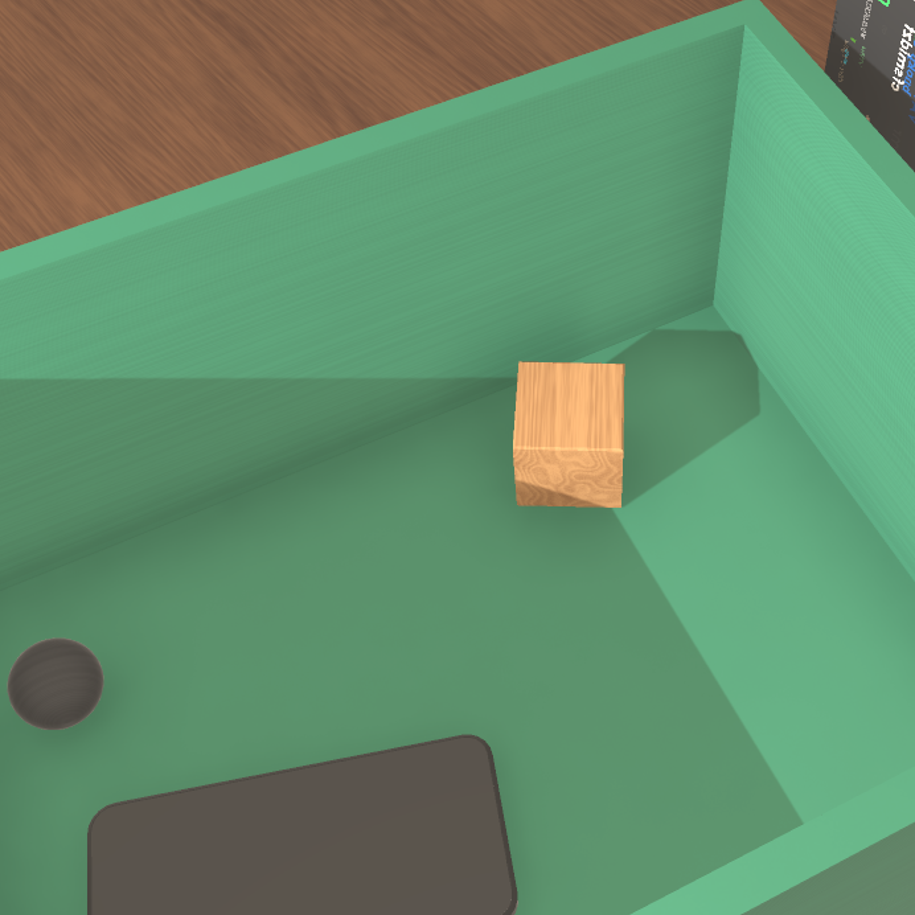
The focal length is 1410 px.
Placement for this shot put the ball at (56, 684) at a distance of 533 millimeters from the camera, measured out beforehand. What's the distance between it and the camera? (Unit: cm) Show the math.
Distance = 53.3 cm, as given
Answer: 53.3 cm
